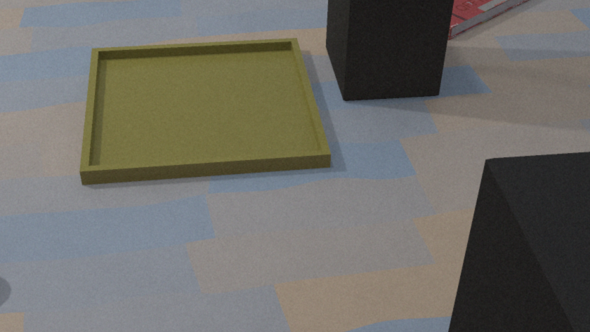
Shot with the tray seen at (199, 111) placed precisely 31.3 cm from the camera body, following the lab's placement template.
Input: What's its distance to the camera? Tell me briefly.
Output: Measured from the camera, the tray seen at (199, 111) is 31.3 cm away.
